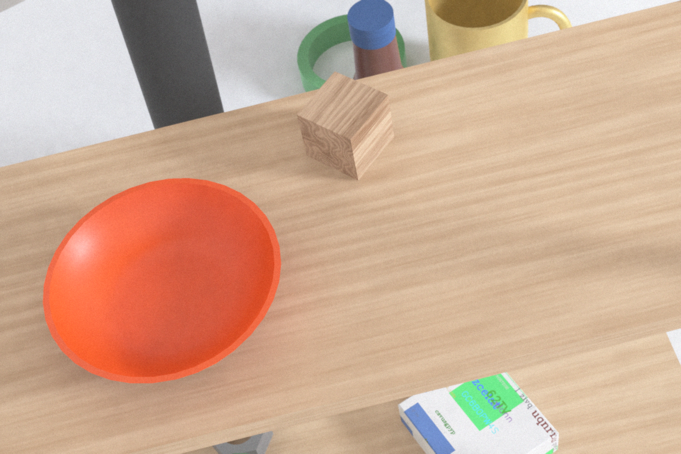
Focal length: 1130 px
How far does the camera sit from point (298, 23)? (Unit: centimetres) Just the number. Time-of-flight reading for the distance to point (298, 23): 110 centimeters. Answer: 110
